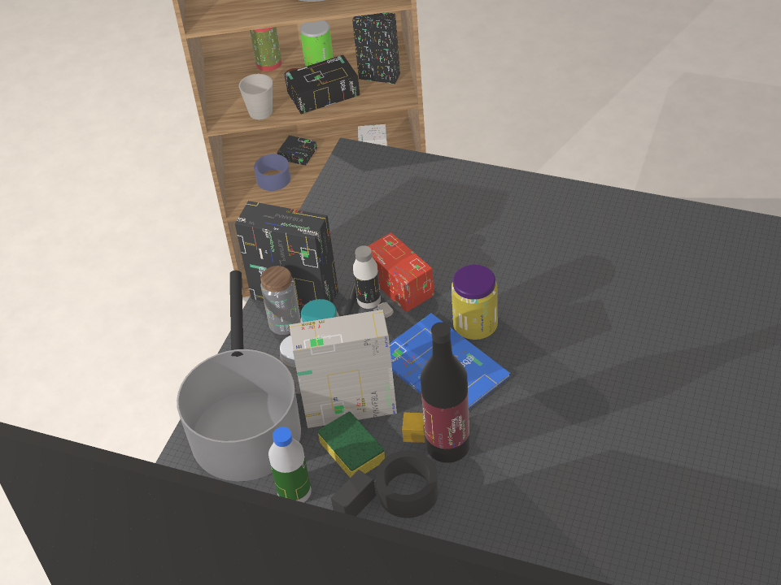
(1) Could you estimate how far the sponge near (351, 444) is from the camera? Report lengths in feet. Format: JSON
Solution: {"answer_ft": 7.2}
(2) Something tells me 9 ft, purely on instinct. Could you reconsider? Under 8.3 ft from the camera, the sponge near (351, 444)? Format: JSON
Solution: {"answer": true}
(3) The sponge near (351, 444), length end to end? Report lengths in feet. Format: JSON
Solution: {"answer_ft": 0.4}
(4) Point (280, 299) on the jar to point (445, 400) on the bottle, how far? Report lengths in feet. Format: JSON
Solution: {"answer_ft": 1.4}
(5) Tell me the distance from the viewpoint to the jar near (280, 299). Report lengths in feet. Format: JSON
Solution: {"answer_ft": 7.7}
